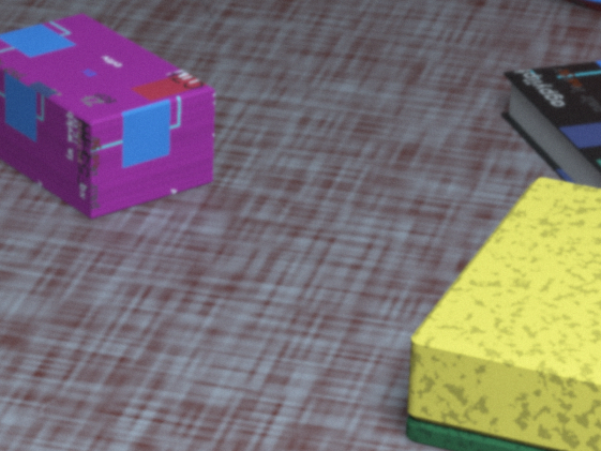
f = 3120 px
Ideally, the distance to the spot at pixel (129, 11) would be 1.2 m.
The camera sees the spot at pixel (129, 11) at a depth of 0.99 m.
